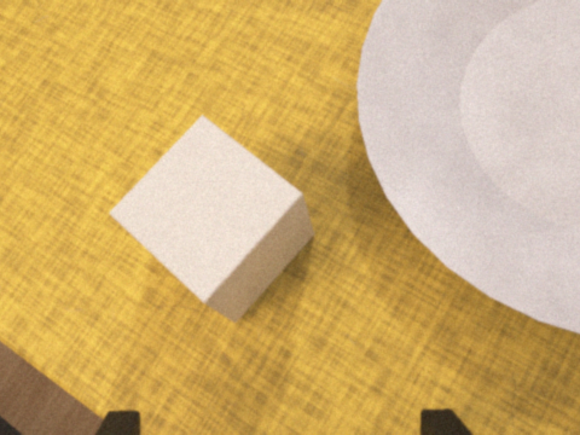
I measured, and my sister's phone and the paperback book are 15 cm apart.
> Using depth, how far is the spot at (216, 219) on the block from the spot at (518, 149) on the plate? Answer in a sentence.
The distance from the spot at (216, 219) on the block to the spot at (518, 149) on the plate is 11 cm.
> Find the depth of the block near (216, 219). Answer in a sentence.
Seen from the camera, the block near (216, 219) lies at a depth of 16 cm.
